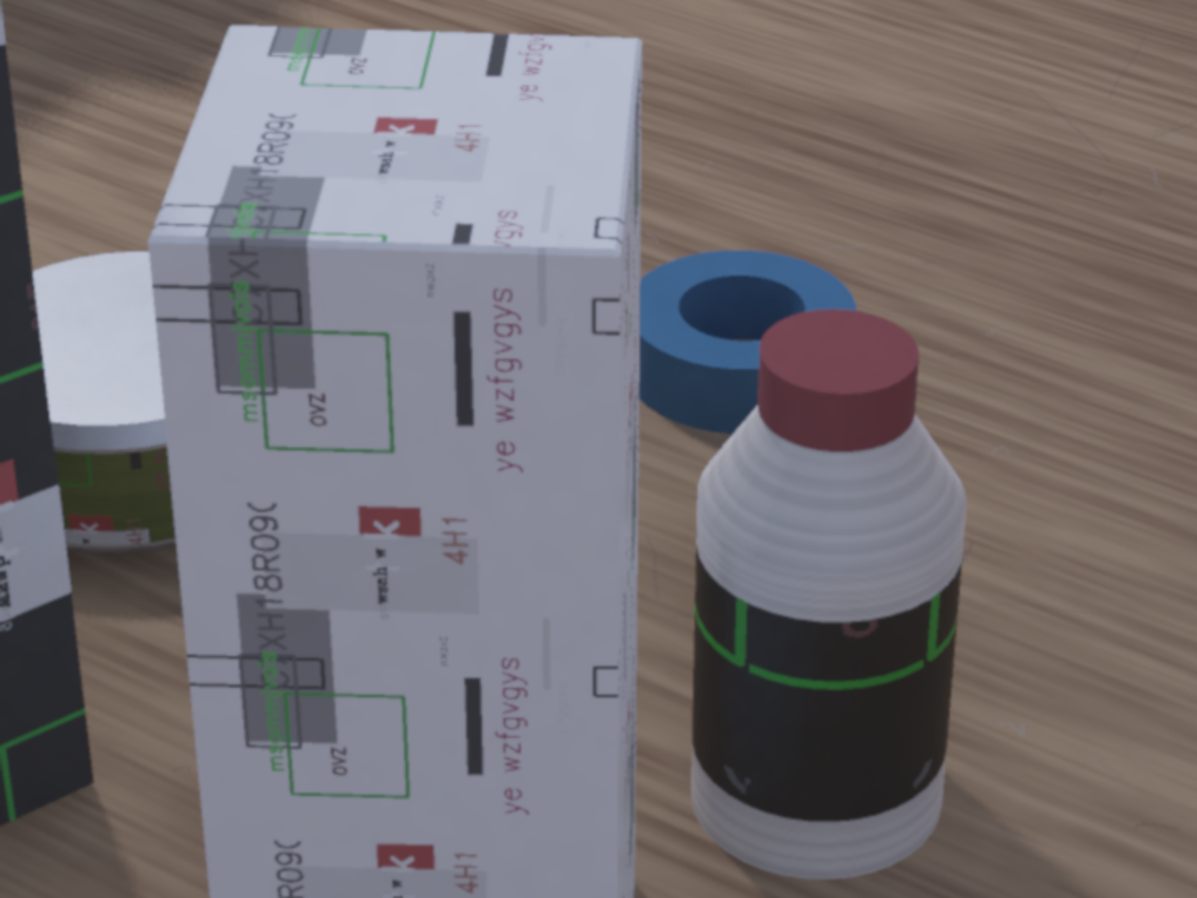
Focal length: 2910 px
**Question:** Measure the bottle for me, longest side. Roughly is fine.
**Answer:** 12 cm

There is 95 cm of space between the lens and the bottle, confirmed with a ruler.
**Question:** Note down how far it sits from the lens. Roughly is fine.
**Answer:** 95 cm

